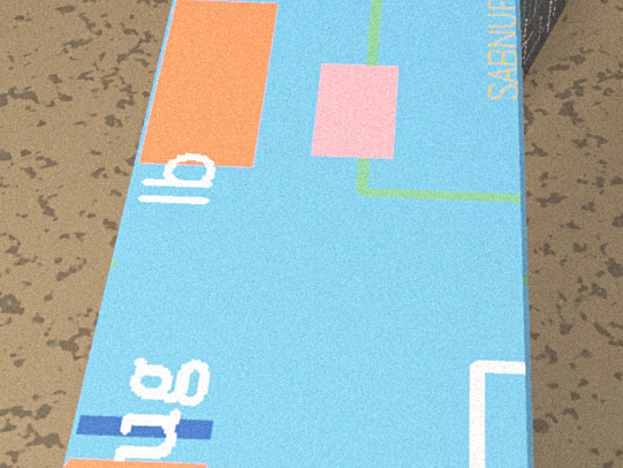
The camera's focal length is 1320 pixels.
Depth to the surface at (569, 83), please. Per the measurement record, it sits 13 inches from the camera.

13 inches.

